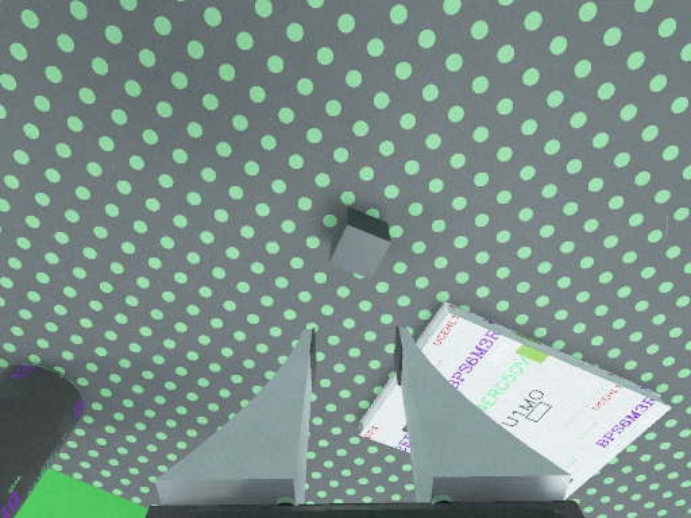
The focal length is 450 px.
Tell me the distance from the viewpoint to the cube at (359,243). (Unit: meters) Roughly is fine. 0.25 m
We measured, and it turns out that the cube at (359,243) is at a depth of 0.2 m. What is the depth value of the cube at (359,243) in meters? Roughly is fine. 0.2 m
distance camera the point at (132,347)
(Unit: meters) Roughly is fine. 0.26 m
